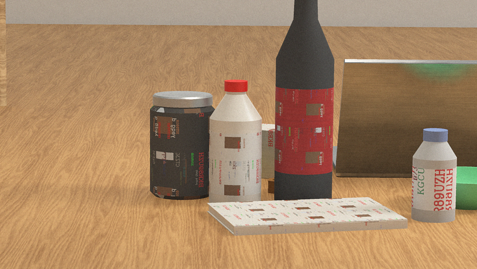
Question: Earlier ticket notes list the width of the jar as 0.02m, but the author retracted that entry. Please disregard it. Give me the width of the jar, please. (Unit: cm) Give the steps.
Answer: Distance from the camera ≈ 193.4 cm
Edge pixels: (150, 145), (209, 145)
Size in the image = 209 - 150 = 59 px
Focal length ≈ 1470 px
Physical size = distance from the camera × size in the image / focal length = 193.4 × 59 / 1470 = 7.8 cm
